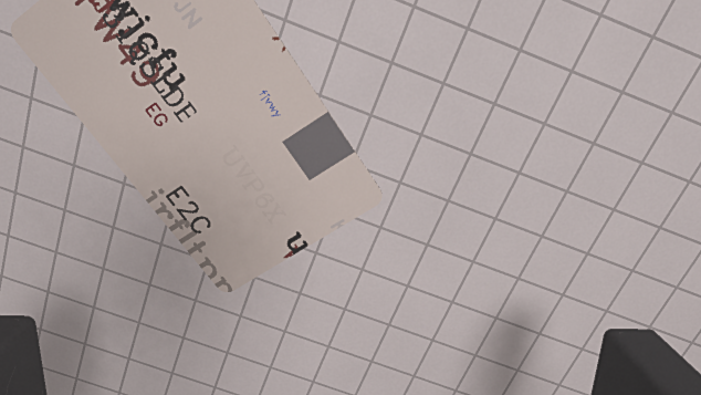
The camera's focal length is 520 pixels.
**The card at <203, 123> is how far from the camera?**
around 0.131 meters

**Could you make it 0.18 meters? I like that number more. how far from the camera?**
around 0.131 meters

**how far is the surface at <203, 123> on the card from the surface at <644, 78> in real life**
around 0.107 meters

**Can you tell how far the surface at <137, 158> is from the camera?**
around 0.134 meters

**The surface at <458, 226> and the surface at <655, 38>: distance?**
around 0.064 meters

